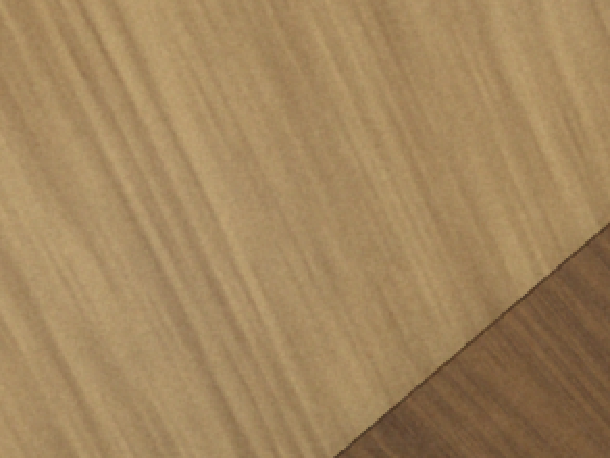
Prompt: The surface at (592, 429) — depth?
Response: 22.2 centimetres.

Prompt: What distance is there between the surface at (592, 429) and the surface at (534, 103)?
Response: 8.6 centimetres.

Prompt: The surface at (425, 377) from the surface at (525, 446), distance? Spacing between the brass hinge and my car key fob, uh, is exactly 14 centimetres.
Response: 3.2 centimetres.

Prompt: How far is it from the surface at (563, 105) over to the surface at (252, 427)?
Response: 11.2 centimetres.

